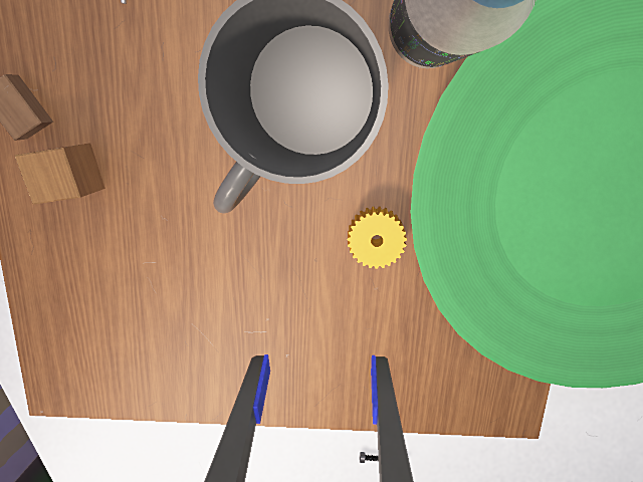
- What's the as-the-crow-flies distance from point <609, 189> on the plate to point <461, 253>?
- 10.3 centimetres
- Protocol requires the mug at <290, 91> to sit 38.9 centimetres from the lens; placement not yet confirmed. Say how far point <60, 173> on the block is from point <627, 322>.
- 37.4 centimetres
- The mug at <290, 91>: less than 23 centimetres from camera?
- No
